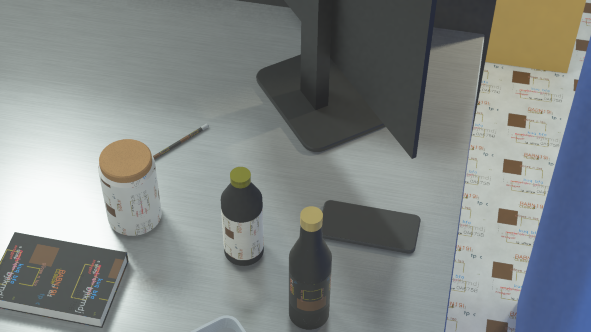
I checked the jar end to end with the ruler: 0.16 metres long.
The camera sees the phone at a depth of 1.79 metres.
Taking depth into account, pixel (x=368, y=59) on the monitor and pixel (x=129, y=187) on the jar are 0.42 metres apart.
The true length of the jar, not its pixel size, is 0.16 metres.
